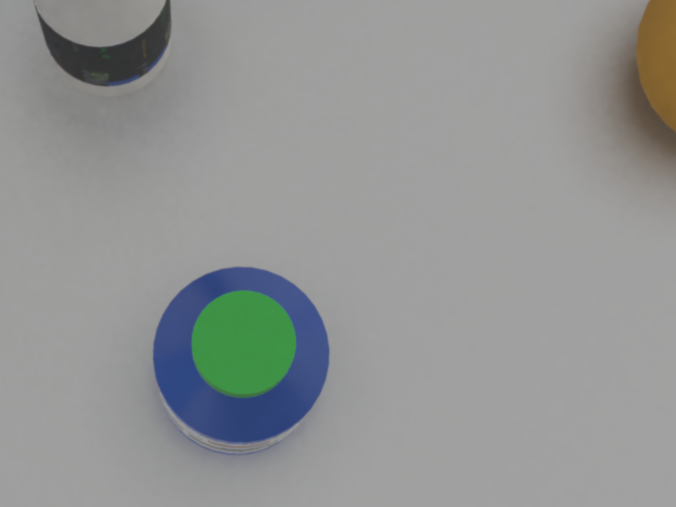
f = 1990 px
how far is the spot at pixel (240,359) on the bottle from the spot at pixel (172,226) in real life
Approximately 4.9 in.
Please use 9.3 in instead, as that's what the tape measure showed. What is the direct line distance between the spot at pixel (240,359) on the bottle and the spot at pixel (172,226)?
9.3 in
